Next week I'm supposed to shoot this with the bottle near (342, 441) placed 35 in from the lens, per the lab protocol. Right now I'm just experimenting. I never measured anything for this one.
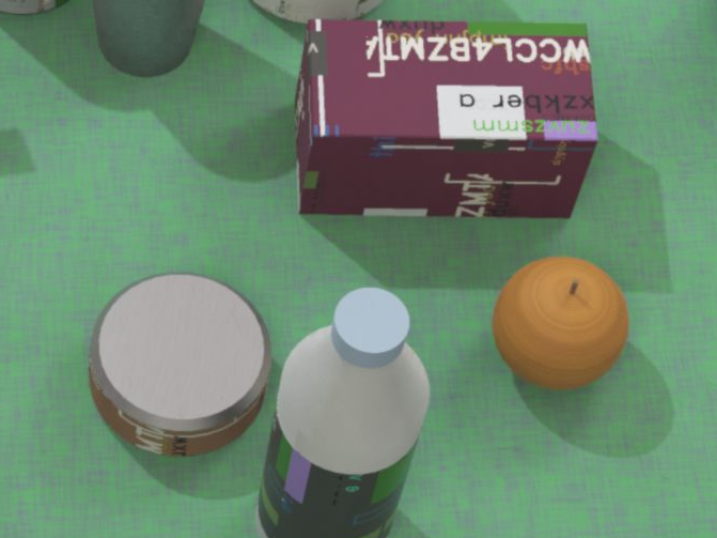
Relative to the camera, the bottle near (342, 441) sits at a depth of 41.9 in.
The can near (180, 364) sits 47.1 in from the camera.
